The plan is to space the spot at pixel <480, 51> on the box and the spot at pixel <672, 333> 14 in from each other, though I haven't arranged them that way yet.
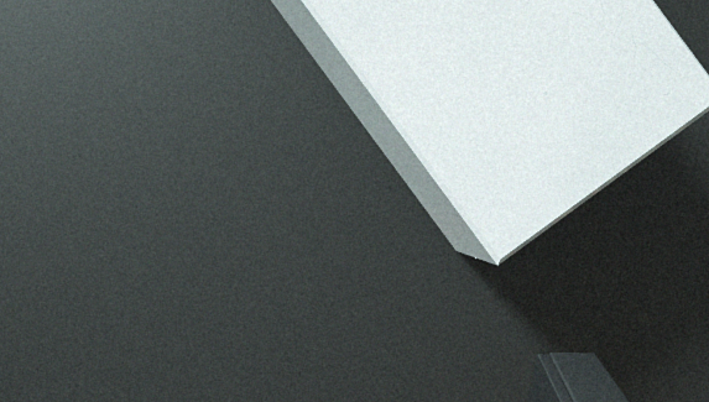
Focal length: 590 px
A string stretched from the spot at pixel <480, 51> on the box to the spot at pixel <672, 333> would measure 3 in.
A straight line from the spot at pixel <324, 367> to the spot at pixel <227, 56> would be 3 in long.
